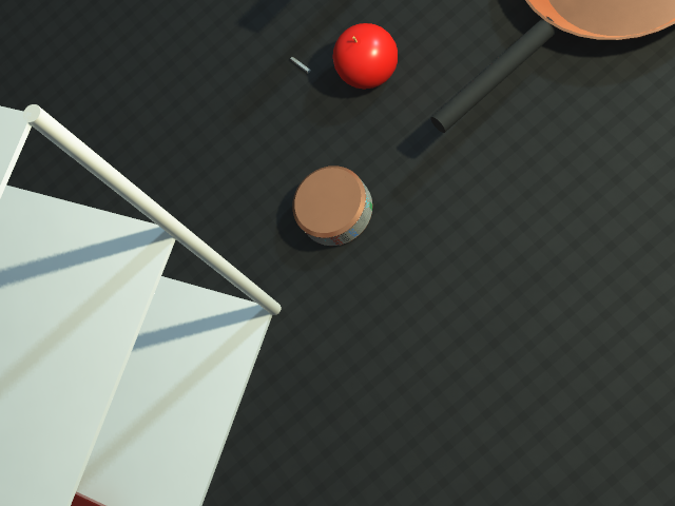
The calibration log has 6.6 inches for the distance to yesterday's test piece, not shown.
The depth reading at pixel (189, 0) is 60.5 inches.
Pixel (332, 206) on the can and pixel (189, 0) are 14.9 inches apart.
